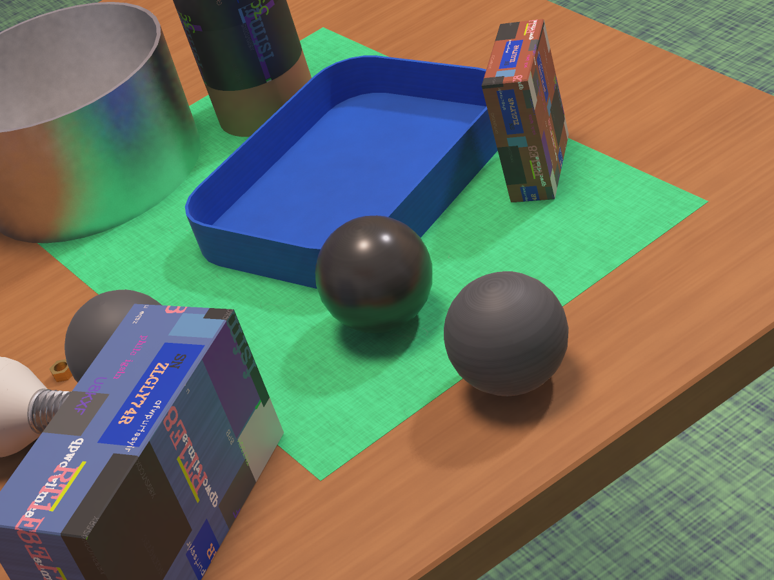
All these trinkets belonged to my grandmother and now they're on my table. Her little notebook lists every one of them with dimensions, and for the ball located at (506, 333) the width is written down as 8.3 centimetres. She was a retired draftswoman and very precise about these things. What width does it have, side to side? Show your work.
True size = 8.3 cm, as given
Answer: 8.3 cm
